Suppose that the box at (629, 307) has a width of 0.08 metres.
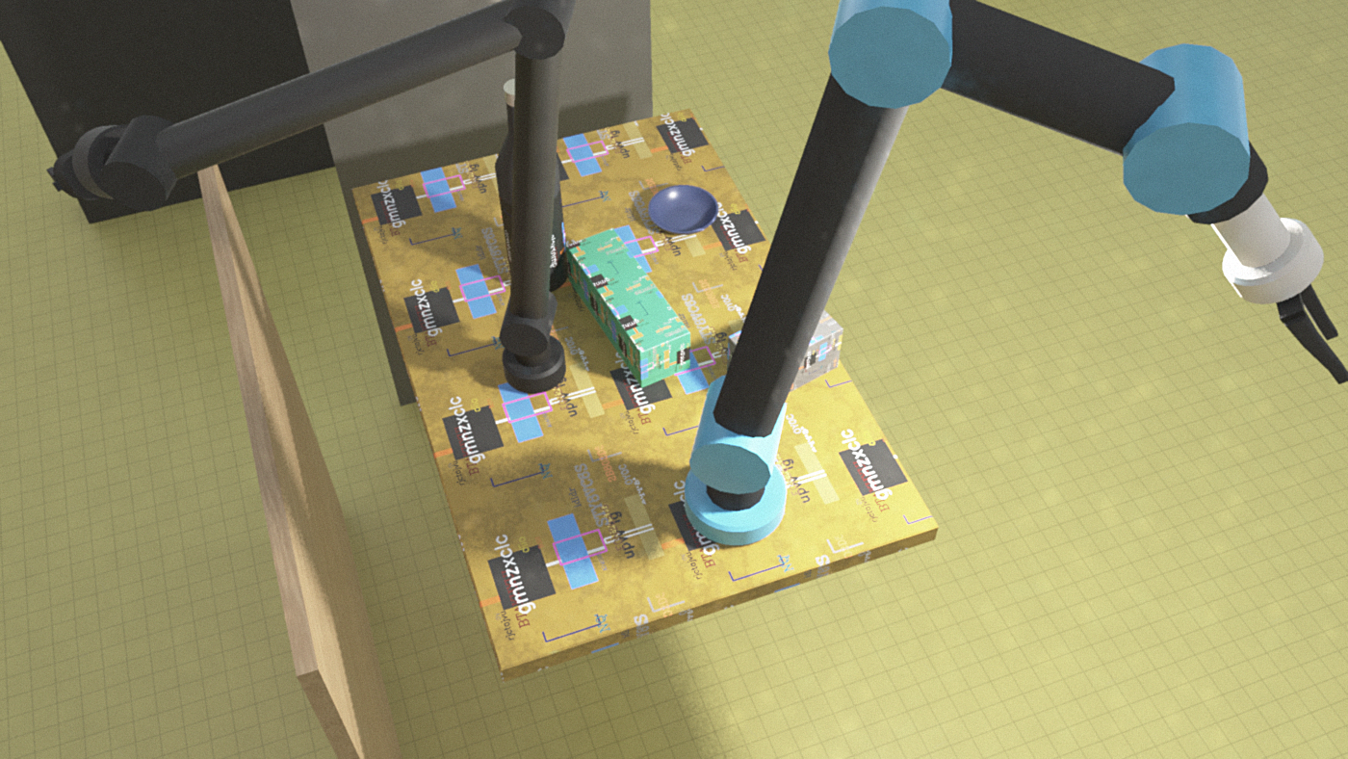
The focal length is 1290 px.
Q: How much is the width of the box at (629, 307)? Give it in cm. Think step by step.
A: True size = 8.0 cm (as stated)
So the width is 8.0 cm.
